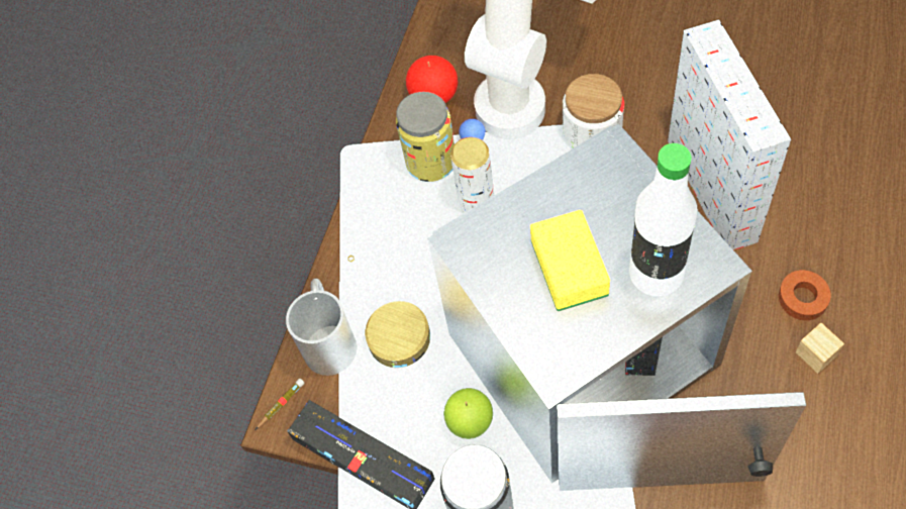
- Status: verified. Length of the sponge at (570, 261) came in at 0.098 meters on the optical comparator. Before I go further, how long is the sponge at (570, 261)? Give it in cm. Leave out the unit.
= 9.8
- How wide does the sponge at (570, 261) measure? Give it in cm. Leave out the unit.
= 6.4
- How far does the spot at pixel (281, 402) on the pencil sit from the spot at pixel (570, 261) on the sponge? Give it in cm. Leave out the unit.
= 48.1
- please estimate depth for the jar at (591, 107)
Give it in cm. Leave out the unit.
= 148.8
